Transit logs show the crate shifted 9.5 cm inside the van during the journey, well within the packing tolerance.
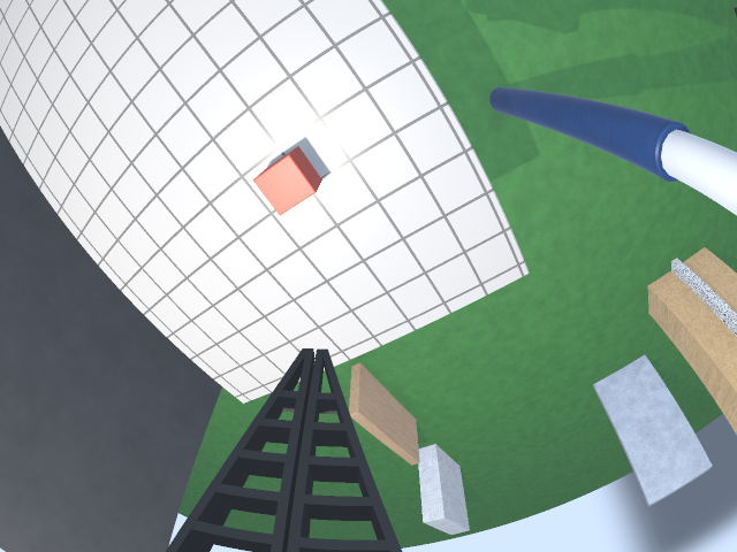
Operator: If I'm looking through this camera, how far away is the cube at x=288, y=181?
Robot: 34.4 cm
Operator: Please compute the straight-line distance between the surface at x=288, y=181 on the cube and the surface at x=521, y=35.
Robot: 103.1 cm
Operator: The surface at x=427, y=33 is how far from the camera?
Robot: 87.8 cm
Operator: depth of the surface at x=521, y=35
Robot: 85.4 cm
